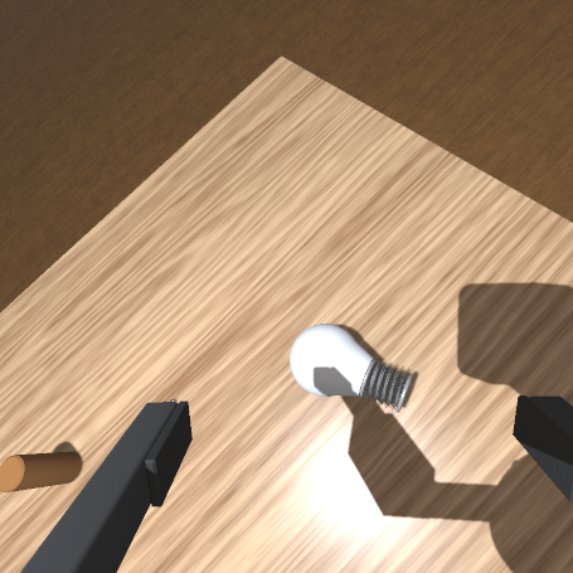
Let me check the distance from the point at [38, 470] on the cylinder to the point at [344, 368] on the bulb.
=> From the point at [38, 470] on the cylinder to the point at [344, 368] on the bulb it is 22.7 centimeters.
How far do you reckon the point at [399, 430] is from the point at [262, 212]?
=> A straight line from the point at [399, 430] to the point at [262, 212] would be 21.2 centimeters long.
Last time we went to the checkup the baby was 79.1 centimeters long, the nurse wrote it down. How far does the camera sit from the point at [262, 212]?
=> The z-distance from the camera to the point at [262, 212] is 33.9 centimeters.
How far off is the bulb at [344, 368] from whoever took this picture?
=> Seen from the camera, the bulb at [344, 368] lies at a depth of 22.6 centimeters.
